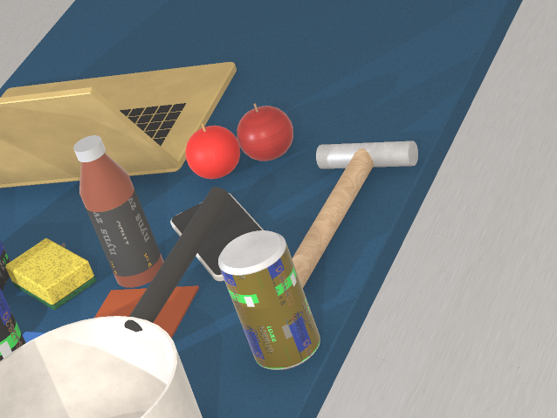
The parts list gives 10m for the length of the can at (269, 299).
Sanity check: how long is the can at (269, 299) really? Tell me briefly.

I think there's been a mix-up: it looks like 0.13m, not 10m.

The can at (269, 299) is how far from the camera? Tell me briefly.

1.68m from the camera.

